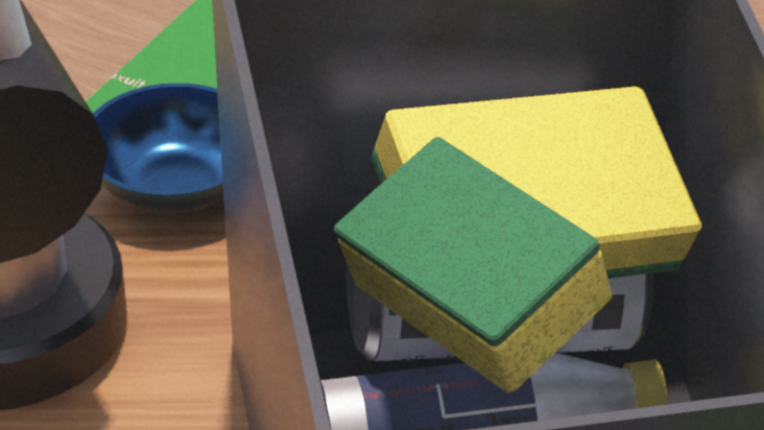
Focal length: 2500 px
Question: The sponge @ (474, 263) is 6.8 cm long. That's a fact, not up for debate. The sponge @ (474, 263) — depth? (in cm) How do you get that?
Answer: Physical span ≈ 6.8 cm (from the question)
Edge pixels: (374, 189), (575, 332)
Span in pixels = √((575 − 374)² + (332 − 189)²) = 247 px
Distance = focal length × physical span / span in pixels = 2500 × 6.8 / 247 = 68.8 cm
